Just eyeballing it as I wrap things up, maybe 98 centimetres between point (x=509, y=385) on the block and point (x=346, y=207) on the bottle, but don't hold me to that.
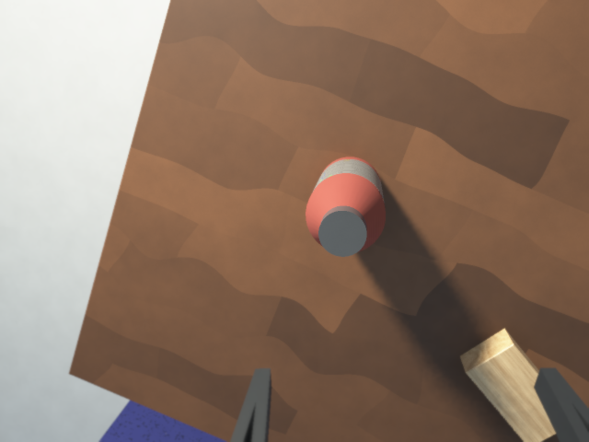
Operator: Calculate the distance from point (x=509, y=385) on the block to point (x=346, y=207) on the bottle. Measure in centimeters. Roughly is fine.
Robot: 26
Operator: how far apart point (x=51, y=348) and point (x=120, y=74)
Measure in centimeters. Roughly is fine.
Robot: 75
